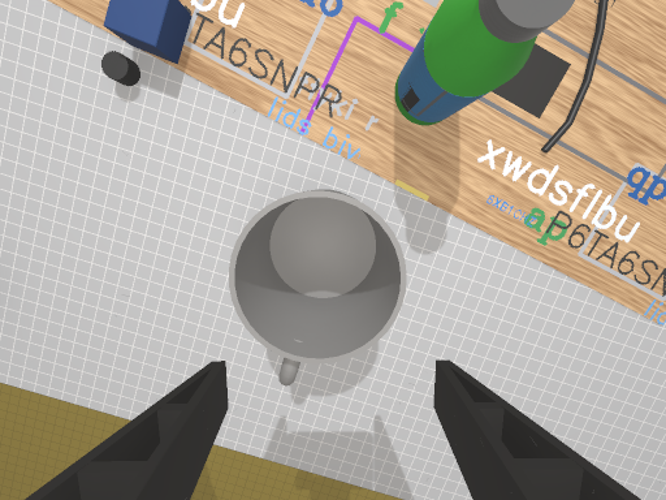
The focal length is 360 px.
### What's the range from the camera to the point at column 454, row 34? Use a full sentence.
The point at column 454, row 34 is at a depth of 156 millimeters.

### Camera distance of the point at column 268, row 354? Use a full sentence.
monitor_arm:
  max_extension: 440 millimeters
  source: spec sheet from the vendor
The depth of the point at column 268, row 354 is 307 millimeters.

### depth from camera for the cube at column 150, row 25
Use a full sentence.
Along the camera's viewing axis, the cube at column 150, row 25 is 231 millimeters out.

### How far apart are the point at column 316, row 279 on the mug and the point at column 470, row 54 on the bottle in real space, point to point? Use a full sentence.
The straight-line distance between the point at column 316, row 279 on the mug and the point at column 470, row 54 on the bottle is 188 millimeters.

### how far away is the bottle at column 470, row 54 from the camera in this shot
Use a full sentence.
The range from the camera to the bottle at column 470, row 54 is 155 millimeters.

